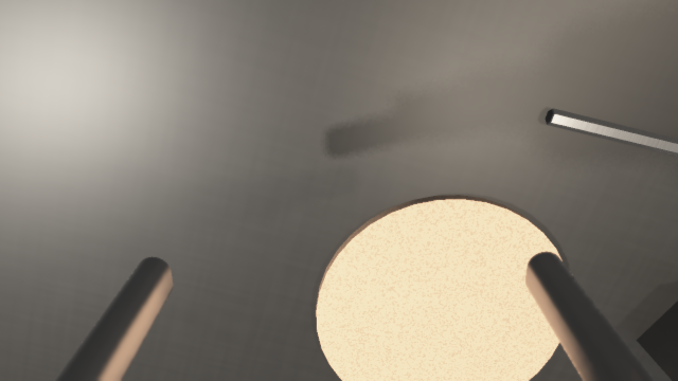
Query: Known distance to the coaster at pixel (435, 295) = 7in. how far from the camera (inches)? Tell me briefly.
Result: According to the information above, 7in.
